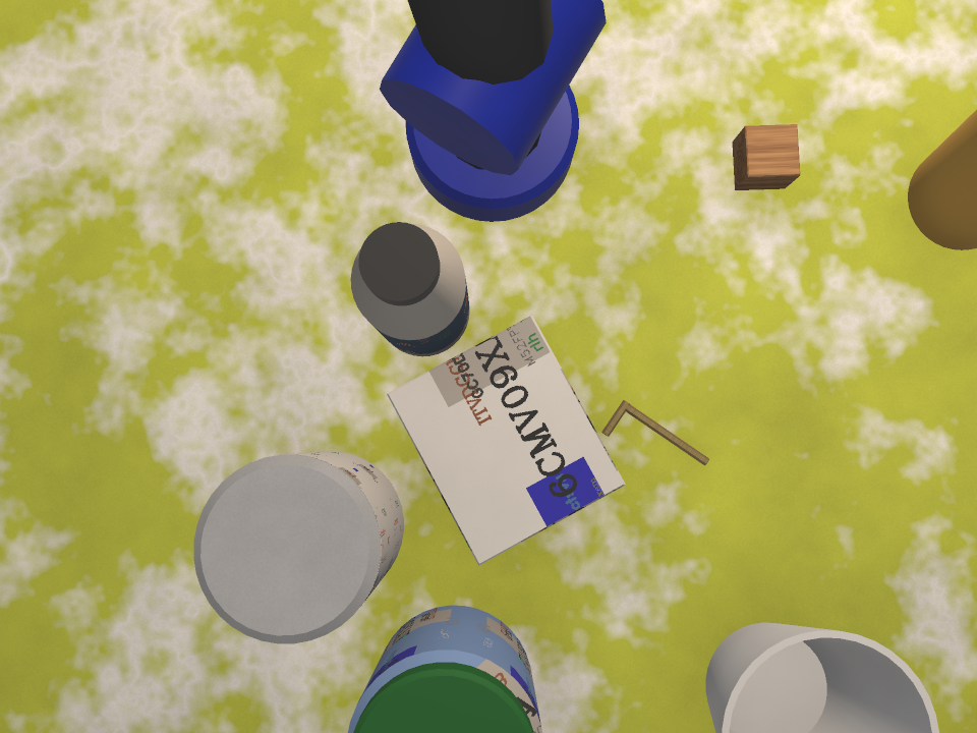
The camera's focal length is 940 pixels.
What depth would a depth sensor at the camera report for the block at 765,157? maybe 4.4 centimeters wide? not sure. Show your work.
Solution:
Actual span ≈ 3.2 cm
Edges: (732, 158), (797, 156)
Apparent span = √((797 - 732)² + (158 - 156)²) = 65 px
Depth = focal length × actual span / apparent span = 940 × 3.2 / 65 = 46.3 cm
